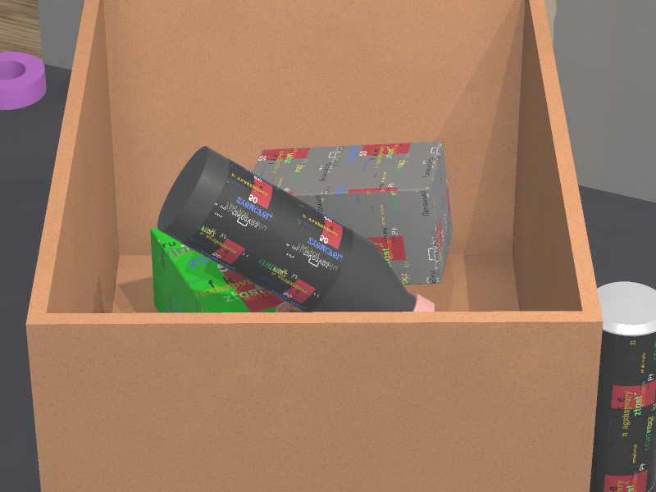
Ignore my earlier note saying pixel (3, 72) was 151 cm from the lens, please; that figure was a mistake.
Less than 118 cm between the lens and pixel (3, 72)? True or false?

False.

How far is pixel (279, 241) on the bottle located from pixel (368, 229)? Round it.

Somewhere around 9 cm.

